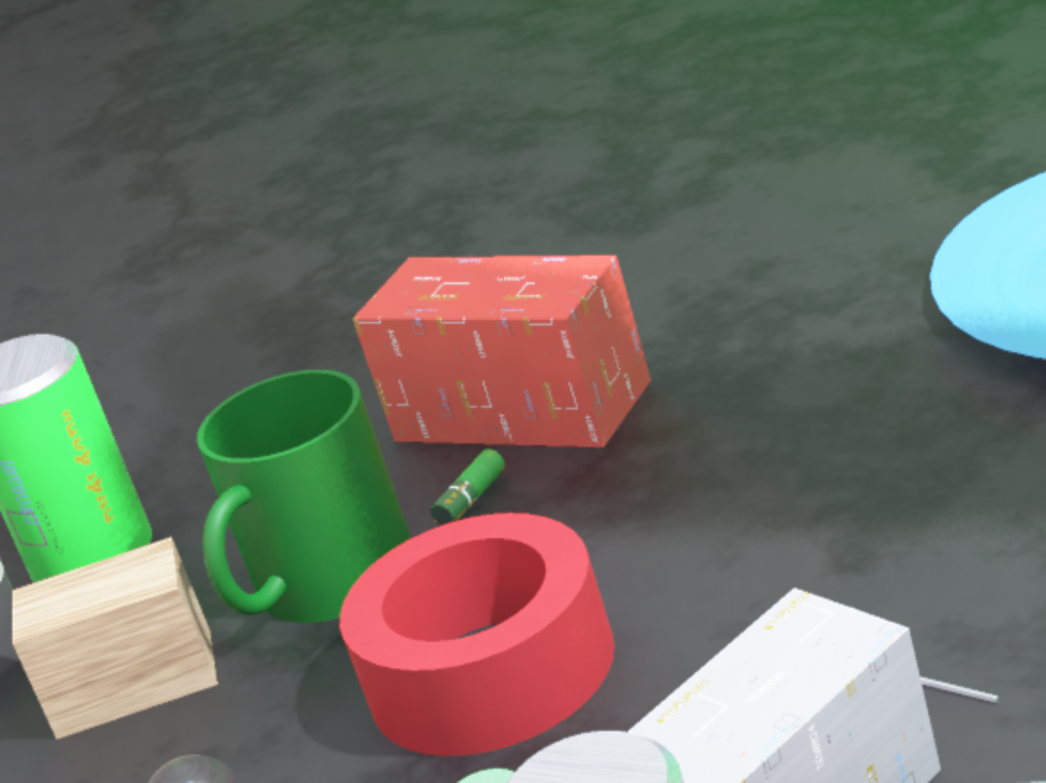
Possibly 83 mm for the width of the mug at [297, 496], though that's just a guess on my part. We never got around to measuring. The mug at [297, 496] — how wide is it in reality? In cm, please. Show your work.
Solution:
Depth ≈ 112.4 cm
Edge pixels: (204, 532), (387, 468)
Size in the image = √((387 - 204)² + (532 - 468)²) = 194 px
Focal length ≈ 2370 px
Actual size = depth × size in the image / focal length = 112.4 × 194 / 2370 = 9.2 cm
